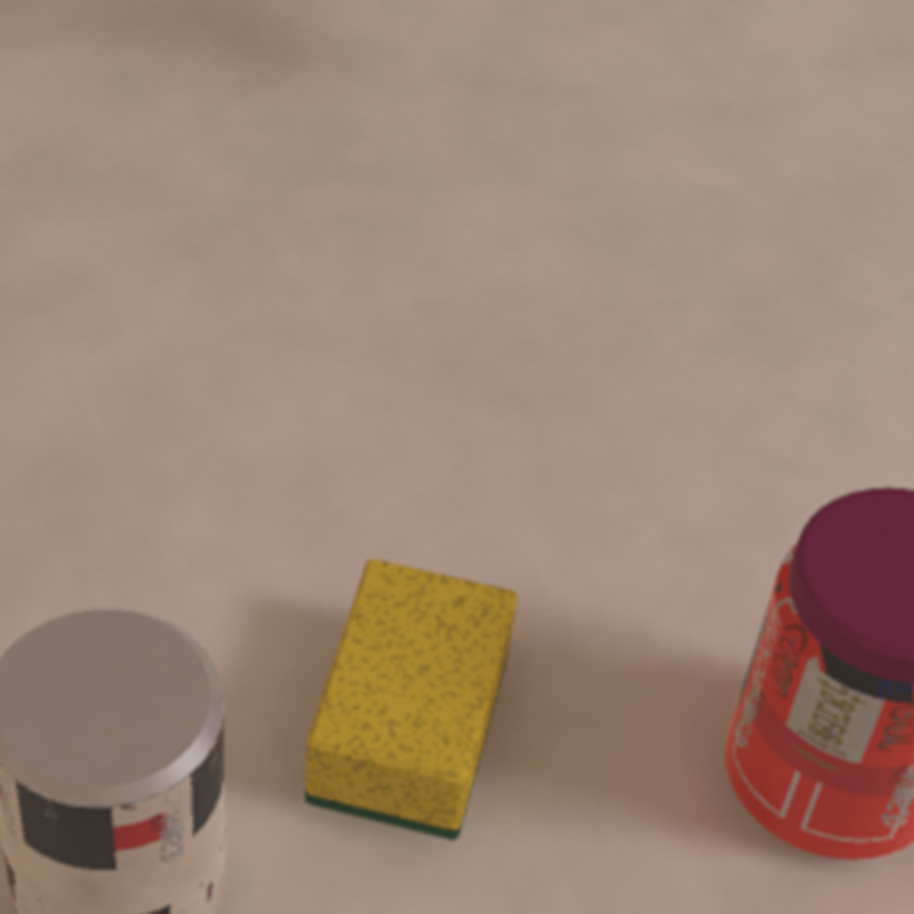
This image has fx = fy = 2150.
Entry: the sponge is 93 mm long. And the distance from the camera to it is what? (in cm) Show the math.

Real size ≈ 9.3 cm, as given
Edges: (374, 821), (441, 574)
Size in pixels = √((441 - 374)² + (821 - 574)²) = 256 px
Distance from the camera = focal length × real size / size in pixels = 2150 × 9.3 / 256 = 78.1 cm
